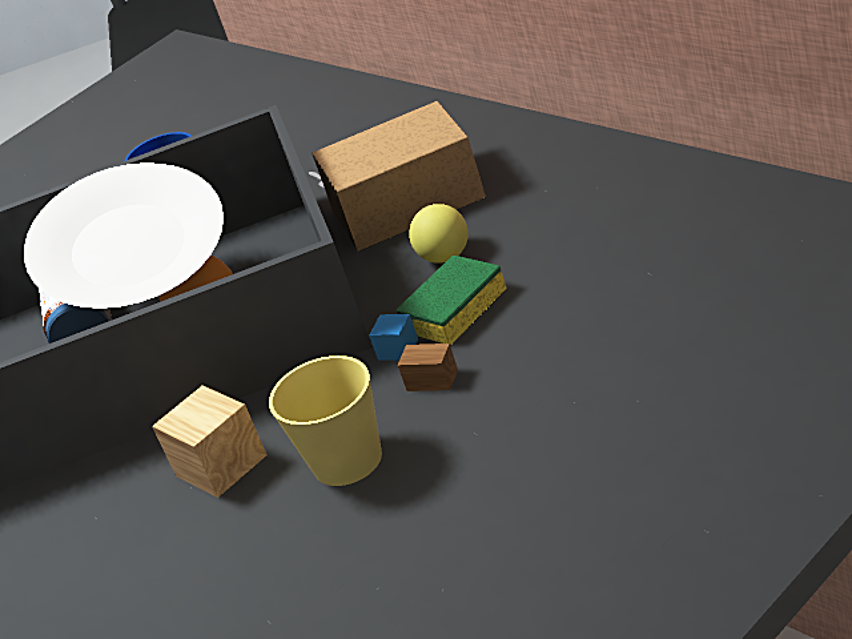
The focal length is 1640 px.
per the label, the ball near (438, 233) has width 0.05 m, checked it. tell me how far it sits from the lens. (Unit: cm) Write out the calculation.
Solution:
Physical size ≈ 5.0 cm (your figure)
Opposite edges: (412, 246), (463, 220)
Size in the image = √((463 − 412)² + (246 − 220)²) = 57 px
Distance from the camera = focal length × physical size ÷ size in the image = 1640 × 5.0 ÷ 57 = 143.9 cm
